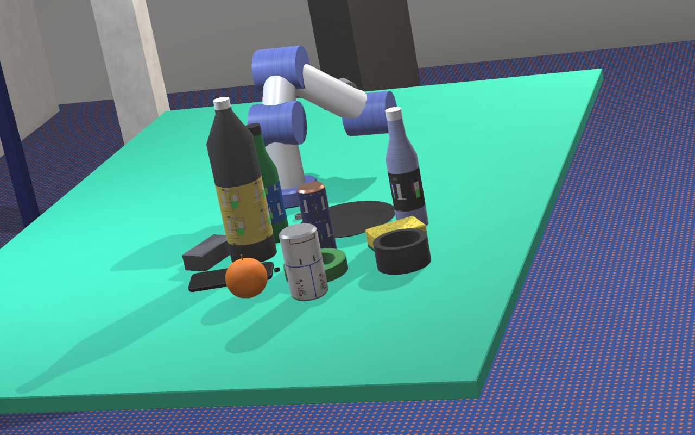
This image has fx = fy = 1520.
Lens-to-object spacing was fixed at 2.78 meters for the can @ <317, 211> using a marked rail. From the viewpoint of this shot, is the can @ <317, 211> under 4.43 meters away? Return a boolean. true
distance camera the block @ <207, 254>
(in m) 2.85
